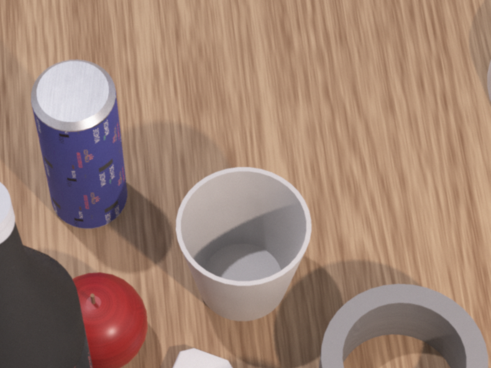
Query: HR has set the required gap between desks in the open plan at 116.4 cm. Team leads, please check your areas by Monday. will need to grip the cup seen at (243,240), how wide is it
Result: 8.4 cm
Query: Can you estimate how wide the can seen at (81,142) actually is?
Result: 5.2 cm
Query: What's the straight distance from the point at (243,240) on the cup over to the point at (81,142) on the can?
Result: 14.9 cm
